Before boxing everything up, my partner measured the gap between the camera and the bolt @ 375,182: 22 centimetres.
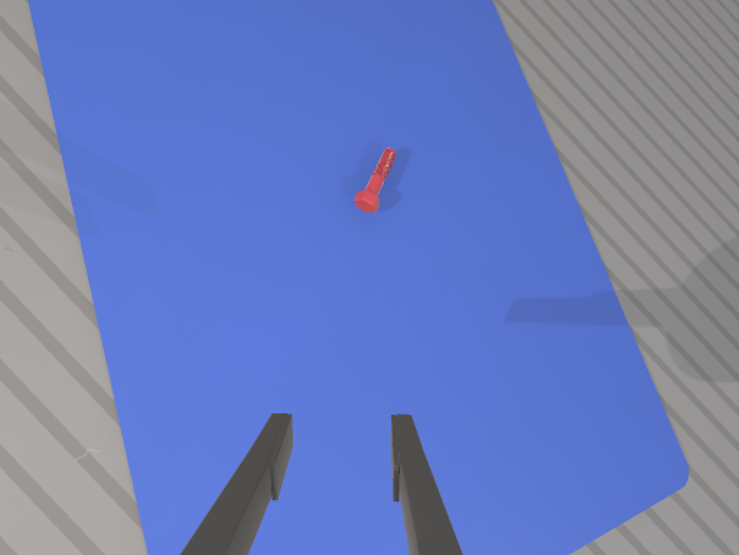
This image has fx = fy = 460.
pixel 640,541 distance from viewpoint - 22.3 centimetres
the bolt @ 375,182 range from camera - 22 centimetres
